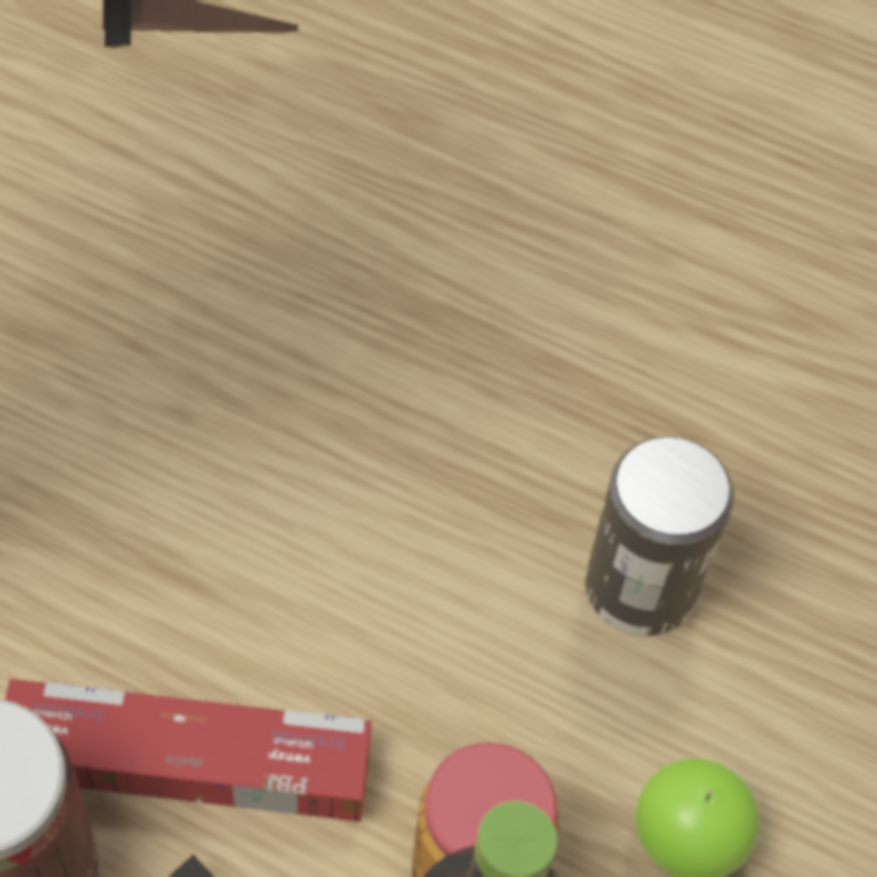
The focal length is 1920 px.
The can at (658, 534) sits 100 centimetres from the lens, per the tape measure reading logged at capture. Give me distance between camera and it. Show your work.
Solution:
Depth = 100.0 cm (from the question)
There's nothing to calculate: the depth is 100.0 cm.
